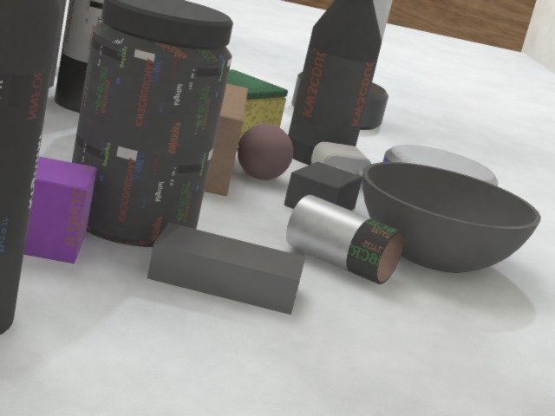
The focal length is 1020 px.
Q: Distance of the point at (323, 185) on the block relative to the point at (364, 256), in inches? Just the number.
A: 4
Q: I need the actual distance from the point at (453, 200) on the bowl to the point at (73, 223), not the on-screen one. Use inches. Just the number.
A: 11
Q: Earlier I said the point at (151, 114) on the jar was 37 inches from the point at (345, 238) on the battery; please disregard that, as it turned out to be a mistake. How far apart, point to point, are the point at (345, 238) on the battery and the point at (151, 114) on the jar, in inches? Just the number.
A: 5
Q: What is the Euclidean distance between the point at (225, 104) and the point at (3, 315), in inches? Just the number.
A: 12
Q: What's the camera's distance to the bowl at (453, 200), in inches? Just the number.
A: 27
